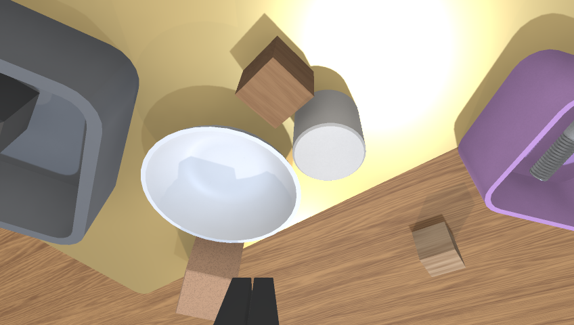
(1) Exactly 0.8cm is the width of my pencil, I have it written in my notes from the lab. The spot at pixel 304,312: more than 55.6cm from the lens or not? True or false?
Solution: false
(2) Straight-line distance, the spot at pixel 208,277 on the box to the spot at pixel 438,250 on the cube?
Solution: 17.2cm
